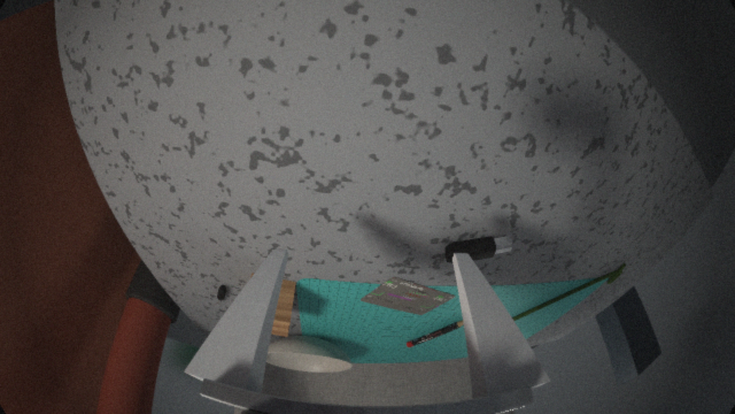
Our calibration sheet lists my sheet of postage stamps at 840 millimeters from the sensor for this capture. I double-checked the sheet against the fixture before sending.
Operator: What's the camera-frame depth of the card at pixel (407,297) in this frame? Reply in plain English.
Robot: It's about 244 millimeters away.
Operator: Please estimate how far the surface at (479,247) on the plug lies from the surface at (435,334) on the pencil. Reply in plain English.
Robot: They're about 206 millimeters apart.
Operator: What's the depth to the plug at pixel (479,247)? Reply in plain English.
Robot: 176 millimeters.
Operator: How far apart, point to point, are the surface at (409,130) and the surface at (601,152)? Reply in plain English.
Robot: Close to 145 millimeters.
